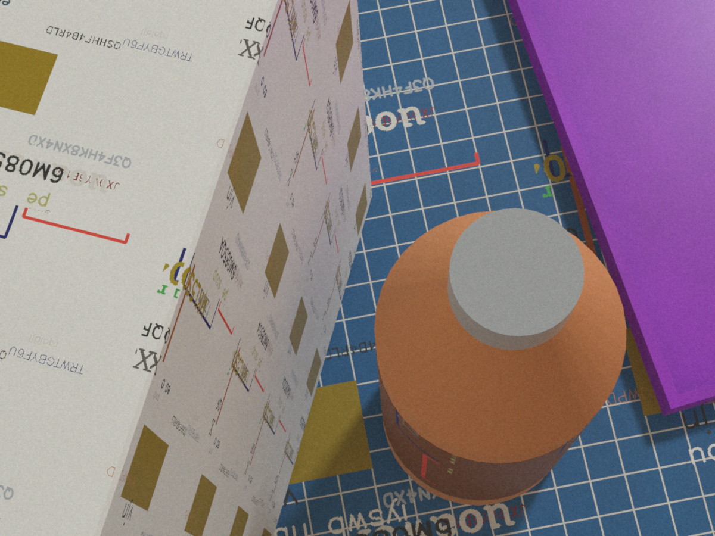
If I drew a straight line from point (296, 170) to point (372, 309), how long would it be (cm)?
15.4 cm

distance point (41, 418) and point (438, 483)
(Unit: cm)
20.2 cm

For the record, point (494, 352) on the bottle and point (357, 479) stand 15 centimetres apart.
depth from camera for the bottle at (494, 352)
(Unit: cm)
28.2 cm

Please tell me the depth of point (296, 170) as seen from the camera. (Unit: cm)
28.9 cm

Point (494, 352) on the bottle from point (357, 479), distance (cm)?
15 cm

